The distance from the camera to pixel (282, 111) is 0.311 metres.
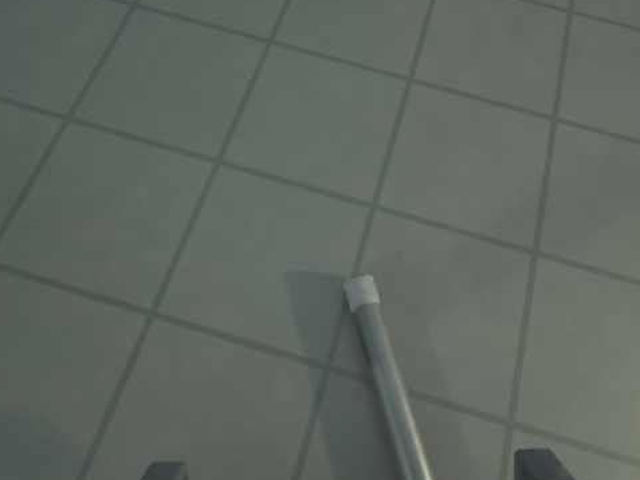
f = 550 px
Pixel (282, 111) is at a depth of 0.311 metres.
